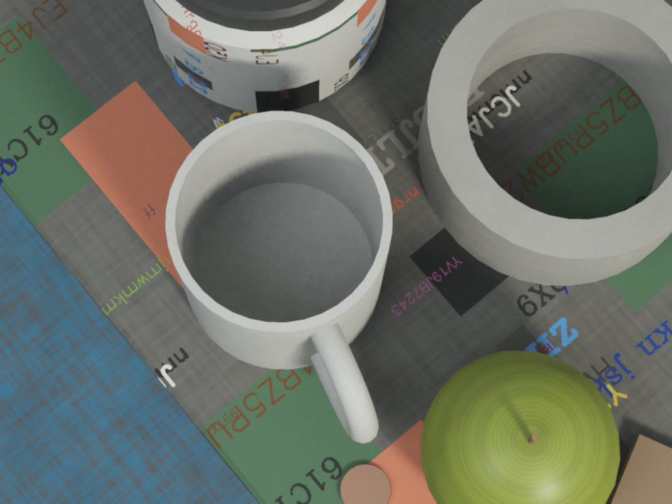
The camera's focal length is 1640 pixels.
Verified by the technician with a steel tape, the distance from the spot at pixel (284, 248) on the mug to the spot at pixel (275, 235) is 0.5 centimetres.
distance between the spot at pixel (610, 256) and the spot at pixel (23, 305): 71.6 centimetres
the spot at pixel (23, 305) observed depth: 112.5 centimetres
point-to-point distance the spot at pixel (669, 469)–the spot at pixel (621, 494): 1.6 centimetres
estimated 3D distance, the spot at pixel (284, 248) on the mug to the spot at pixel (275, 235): 0.5 centimetres
